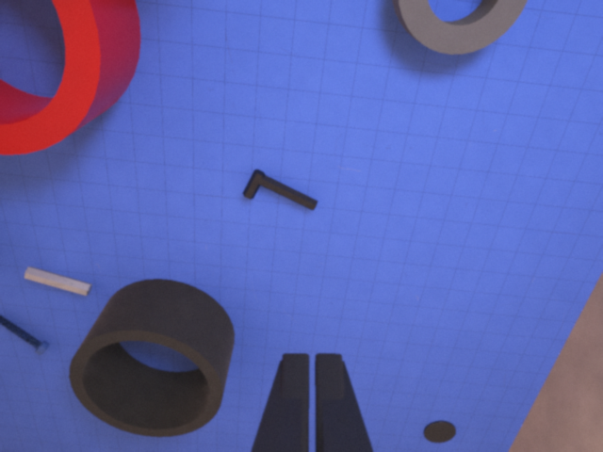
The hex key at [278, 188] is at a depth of 9.9 inches.
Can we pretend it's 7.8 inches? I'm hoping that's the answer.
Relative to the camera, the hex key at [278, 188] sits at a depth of 9.9 inches.
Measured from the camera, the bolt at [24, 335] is 12.3 inches away.
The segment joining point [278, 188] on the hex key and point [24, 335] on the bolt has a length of 8.2 inches.
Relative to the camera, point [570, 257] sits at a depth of 10.9 inches.
